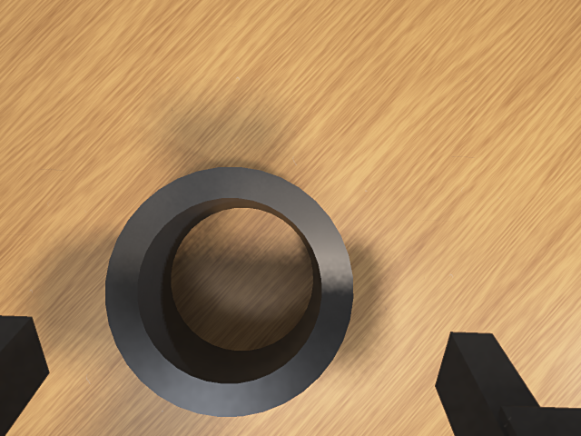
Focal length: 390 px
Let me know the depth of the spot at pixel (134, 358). About 16 cm.
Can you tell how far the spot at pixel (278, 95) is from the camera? Its depth is about 21 cm.
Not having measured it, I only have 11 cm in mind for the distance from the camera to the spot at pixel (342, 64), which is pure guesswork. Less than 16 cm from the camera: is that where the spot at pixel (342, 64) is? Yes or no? no
